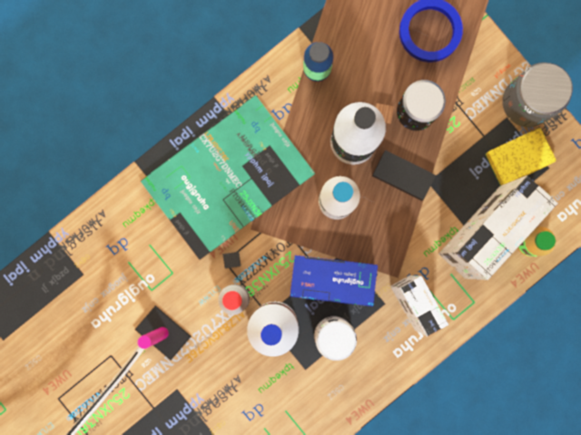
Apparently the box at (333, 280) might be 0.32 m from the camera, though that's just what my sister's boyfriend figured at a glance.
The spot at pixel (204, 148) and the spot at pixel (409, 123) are 0.34 m apart.
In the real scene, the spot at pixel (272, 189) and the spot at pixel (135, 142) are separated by 0.77 m, point to point.
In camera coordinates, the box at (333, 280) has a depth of 1.79 m.
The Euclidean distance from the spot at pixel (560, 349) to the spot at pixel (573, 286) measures 0.14 m.
